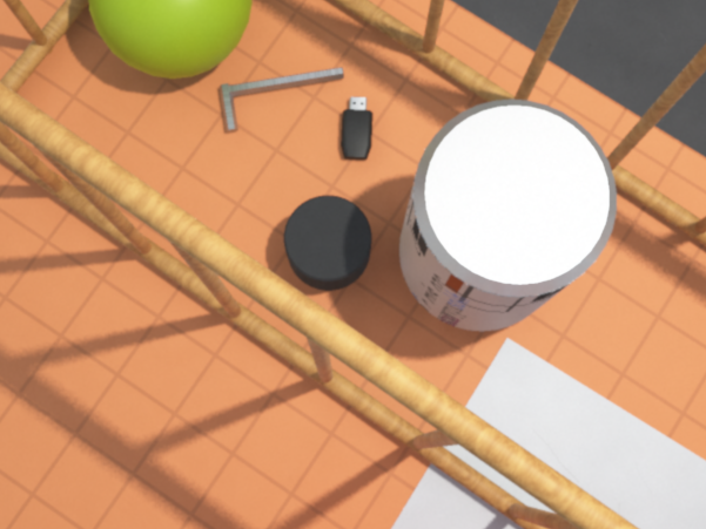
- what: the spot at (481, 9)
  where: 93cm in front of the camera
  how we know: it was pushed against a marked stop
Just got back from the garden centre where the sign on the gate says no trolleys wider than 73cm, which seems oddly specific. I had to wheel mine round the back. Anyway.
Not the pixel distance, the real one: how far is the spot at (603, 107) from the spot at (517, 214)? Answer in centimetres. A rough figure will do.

about 12cm

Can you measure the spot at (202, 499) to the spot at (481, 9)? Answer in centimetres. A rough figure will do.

about 67cm

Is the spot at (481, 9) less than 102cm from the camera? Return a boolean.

true

